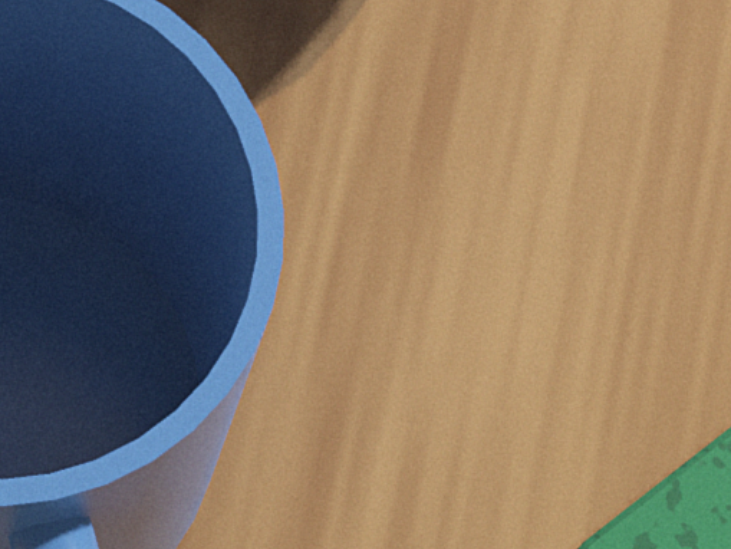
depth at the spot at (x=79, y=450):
0.414 m
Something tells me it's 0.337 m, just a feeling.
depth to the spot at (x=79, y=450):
0.414 m
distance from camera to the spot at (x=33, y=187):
0.418 m
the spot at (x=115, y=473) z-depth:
0.332 m
